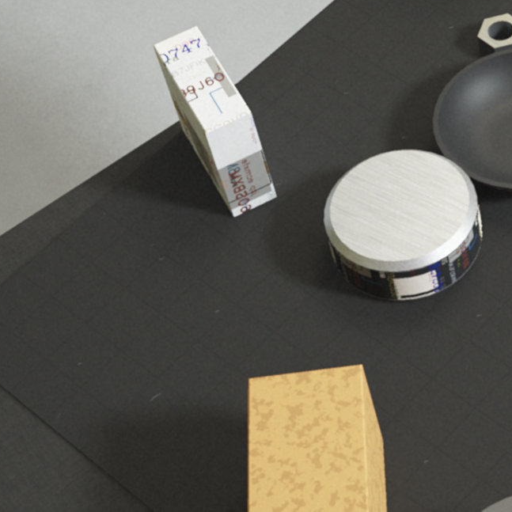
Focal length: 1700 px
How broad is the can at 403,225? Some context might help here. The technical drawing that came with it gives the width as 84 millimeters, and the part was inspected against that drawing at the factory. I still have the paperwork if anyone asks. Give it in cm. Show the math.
True size ≈ 8.4 cm, as given
Answer: 8.4 cm
